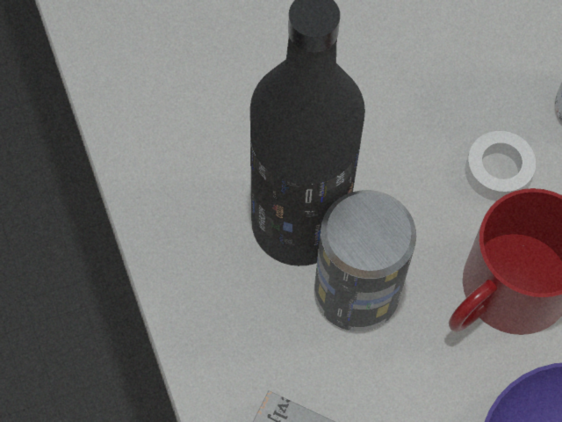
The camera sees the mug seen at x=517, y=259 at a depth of 40 inches.
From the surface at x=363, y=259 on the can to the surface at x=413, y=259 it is 6 inches.
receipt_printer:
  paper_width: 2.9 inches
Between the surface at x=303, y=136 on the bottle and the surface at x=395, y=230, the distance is 4 inches.
